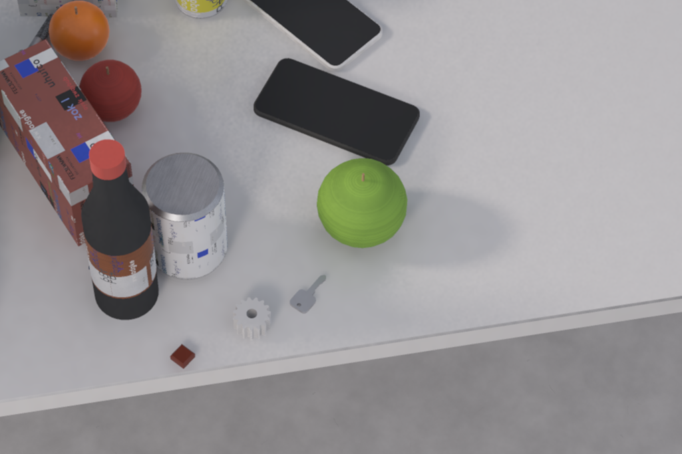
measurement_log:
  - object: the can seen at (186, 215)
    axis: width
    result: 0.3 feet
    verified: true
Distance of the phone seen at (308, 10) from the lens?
approximately 9.1 feet
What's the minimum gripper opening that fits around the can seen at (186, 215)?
0.3 feet
